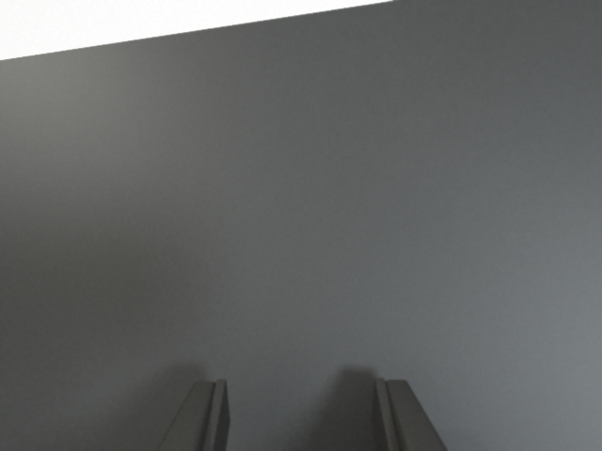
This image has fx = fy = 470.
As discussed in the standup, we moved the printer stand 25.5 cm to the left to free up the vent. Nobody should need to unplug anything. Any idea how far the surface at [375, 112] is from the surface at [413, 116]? I'd say 1.1 cm.
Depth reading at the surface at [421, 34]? Approximately 14 cm.
